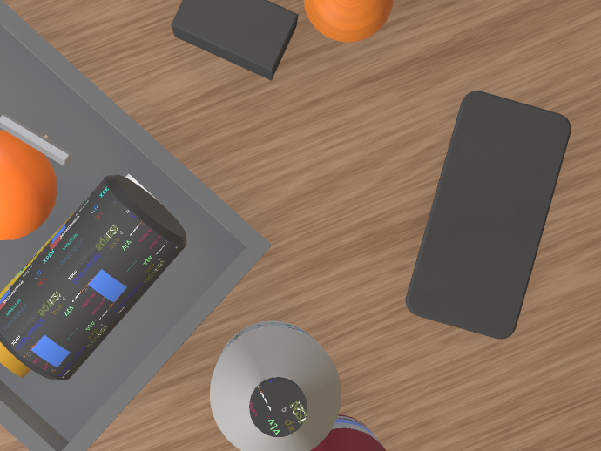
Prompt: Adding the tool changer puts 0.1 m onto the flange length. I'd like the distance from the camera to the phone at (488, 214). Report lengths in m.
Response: 1.25

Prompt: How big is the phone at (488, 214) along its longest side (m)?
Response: 0.16

